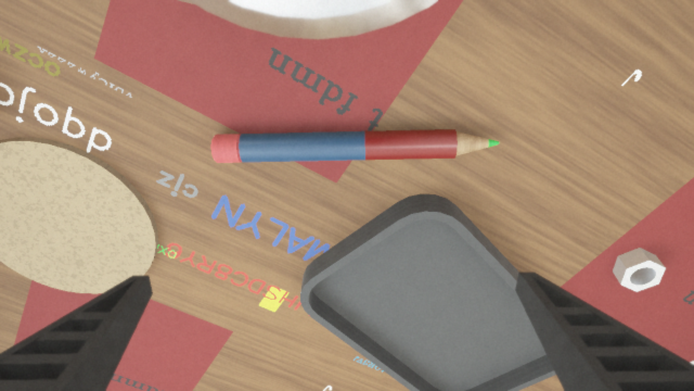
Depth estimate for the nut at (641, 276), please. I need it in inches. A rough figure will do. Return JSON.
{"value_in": 10}
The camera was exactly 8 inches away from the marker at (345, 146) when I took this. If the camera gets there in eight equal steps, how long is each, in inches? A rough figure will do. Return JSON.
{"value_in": 1}
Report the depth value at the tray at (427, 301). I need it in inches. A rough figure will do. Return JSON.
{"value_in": 11}
